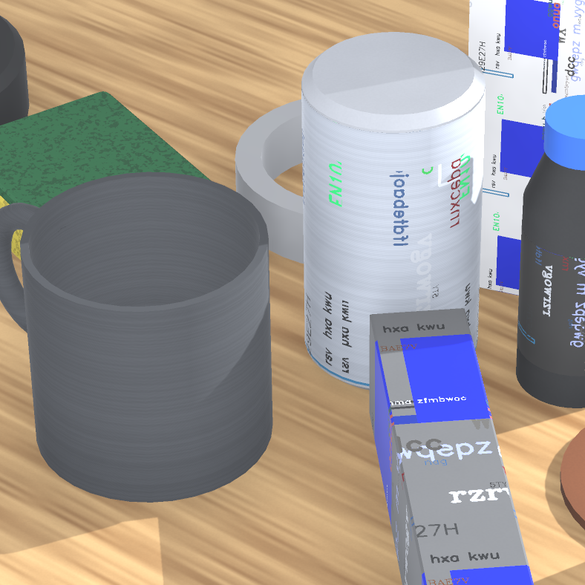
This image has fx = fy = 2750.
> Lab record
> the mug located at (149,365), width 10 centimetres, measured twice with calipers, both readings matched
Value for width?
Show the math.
Real size ≈ 10.0 cm (given)
Answer: 10.0 cm
